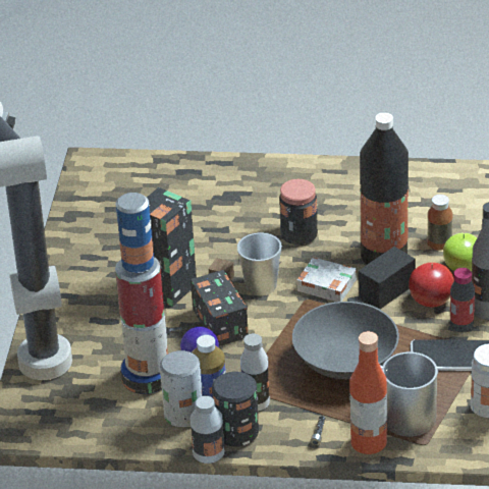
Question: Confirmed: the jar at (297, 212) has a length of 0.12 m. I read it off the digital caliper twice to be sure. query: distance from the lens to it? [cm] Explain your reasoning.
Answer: True size ≈ 12.0 cm, as given
Opposite edges: (297, 179), (299, 244)
Size in pixels = √((299 - 297)² + (244 - 179)²) = 65 px
Focal length ≈ 2060 px
Depth = focal length · true size / size in pixels = 2060 · 12.0 / 65 = 380.3 cm
